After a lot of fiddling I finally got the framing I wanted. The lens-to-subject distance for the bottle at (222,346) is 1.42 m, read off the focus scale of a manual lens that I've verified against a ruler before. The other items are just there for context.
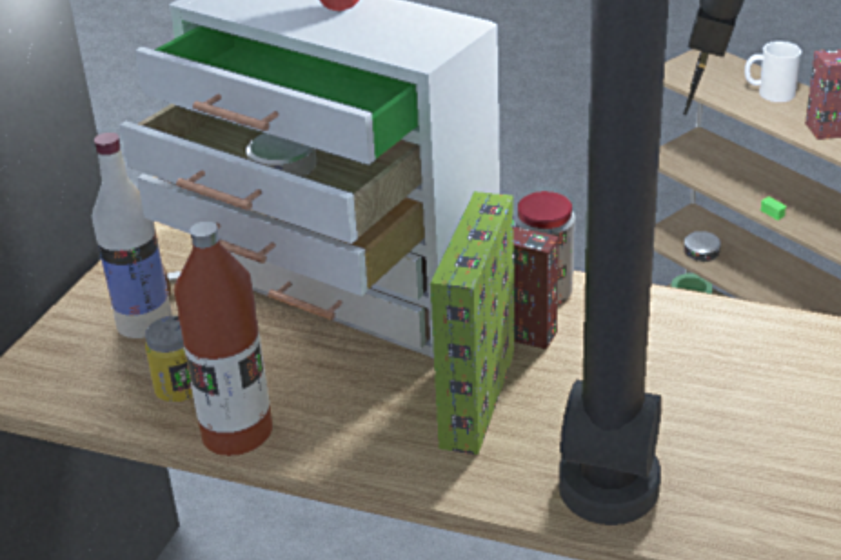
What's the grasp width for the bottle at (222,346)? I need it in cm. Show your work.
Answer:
Depth = 142.0 cm (as stated)
Opposite edges: (184, 344), (258, 332)
Size in pixels = √((258 − 184)² + (344 − 332)²) = 75 px
Focal length ≈ 1200 px
Physical size = depth × size in pixels / focal length = 142.0 × 75 / 1200 = 8.9 cm
